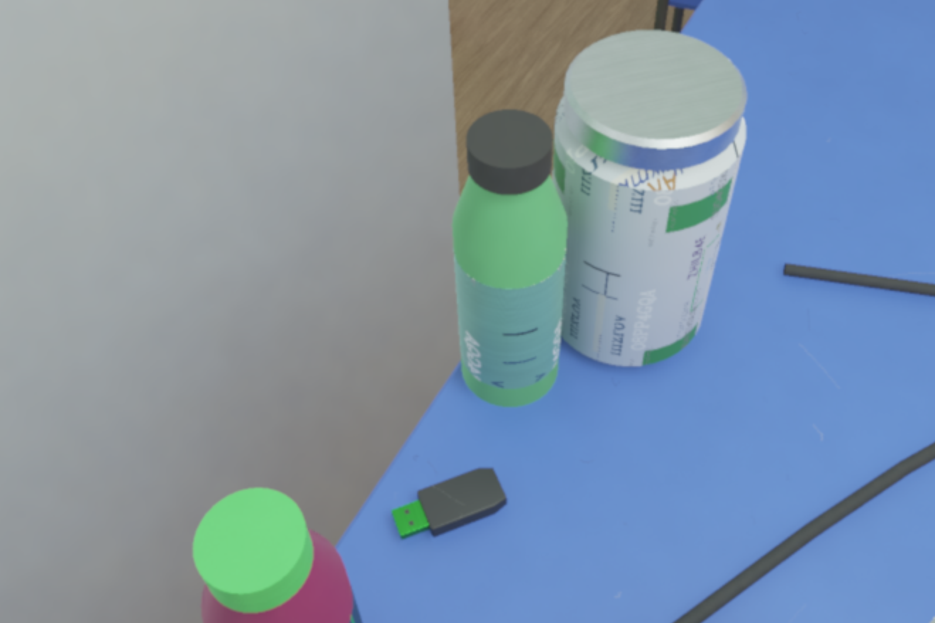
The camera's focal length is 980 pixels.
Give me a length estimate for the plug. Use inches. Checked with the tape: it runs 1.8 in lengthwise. That's given as 1.8 in.
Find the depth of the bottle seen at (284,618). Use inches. That's 10.8 in.
